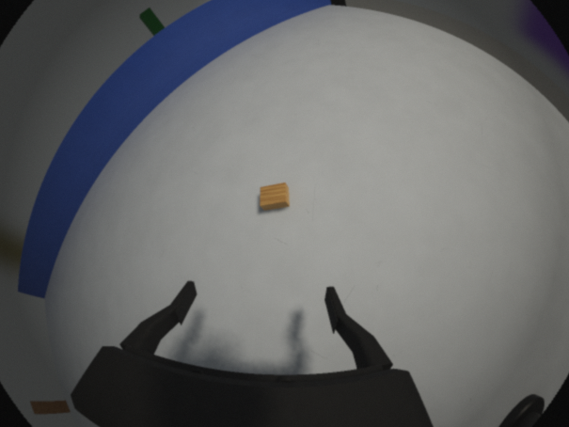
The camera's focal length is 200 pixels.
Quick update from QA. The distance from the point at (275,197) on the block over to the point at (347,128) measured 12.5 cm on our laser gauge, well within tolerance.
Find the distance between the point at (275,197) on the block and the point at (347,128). 12.5 cm
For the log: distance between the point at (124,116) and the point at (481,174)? 76.1 cm
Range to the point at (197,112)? 34.7 cm
